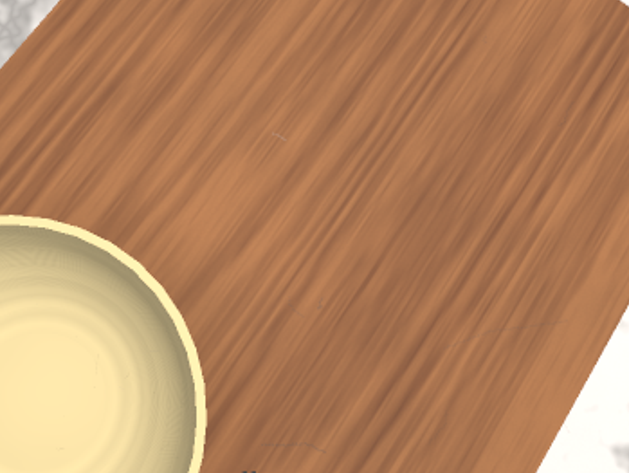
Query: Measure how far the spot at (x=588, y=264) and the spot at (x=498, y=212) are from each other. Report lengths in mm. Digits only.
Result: 44
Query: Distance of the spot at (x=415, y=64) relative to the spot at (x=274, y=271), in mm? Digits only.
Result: 110
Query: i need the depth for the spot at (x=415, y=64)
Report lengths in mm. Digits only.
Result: 243
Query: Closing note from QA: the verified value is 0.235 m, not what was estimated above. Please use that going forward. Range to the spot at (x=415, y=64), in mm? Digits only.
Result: 235
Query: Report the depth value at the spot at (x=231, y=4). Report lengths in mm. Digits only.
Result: 225
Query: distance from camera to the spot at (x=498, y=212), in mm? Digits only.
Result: 233
